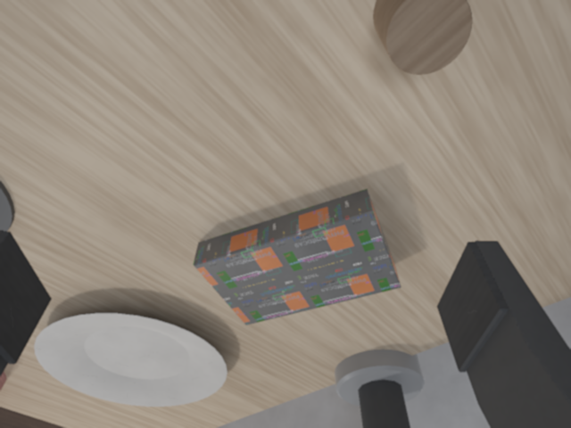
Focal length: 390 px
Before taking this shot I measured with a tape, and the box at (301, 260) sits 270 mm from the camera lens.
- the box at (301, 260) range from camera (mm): 270
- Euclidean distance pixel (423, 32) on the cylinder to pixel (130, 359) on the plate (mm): 394
